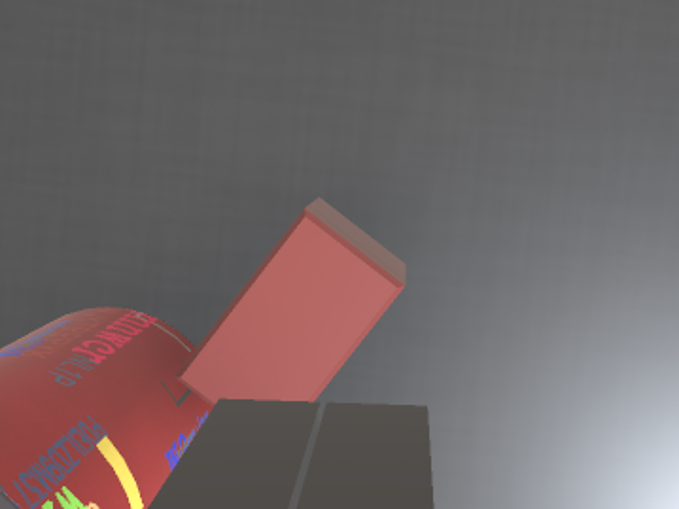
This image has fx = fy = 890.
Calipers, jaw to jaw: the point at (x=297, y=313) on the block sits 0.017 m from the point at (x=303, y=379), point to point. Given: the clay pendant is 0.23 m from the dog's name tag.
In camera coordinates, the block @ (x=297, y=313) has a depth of 0.226 m.
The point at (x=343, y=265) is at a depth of 0.223 m.
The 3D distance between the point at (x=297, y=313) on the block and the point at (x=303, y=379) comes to 0.017 m.
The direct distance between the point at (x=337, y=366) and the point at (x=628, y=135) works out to 0.107 m.
